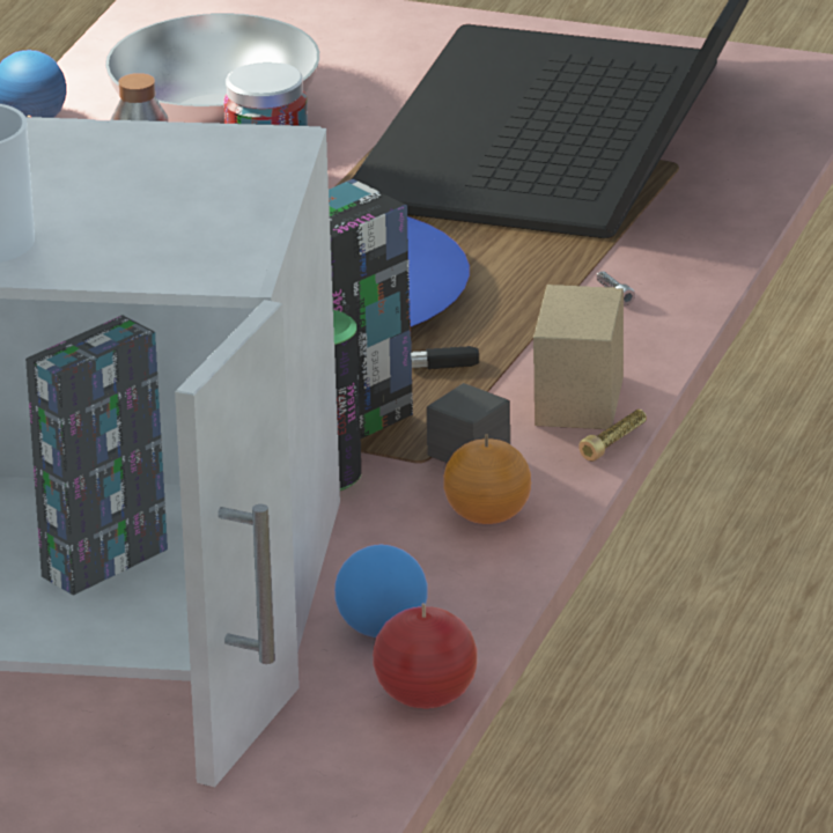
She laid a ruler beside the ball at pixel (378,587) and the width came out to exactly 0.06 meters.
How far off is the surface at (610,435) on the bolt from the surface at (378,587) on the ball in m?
~0.3 meters
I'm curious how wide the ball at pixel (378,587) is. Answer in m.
0.06 meters
